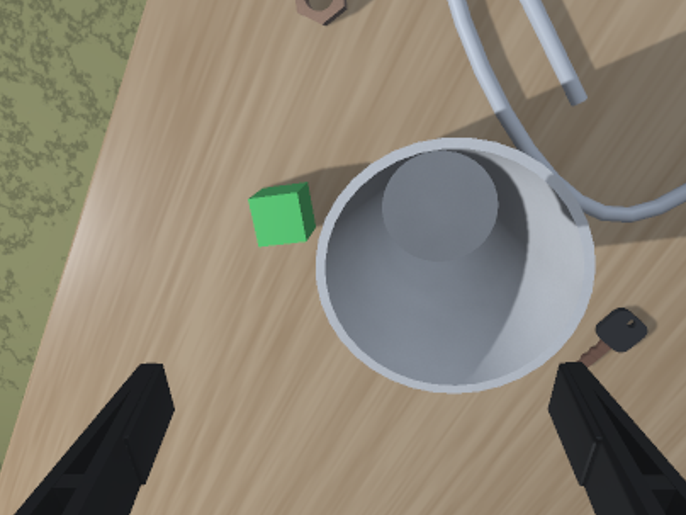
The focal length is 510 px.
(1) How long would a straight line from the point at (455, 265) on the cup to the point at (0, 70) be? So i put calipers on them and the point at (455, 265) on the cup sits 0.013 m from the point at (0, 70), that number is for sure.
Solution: 0.013 m can't be right. It looks like about 1.093 m.
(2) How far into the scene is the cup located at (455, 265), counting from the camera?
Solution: The camera is 0.227 m from the cup located at (455, 265).
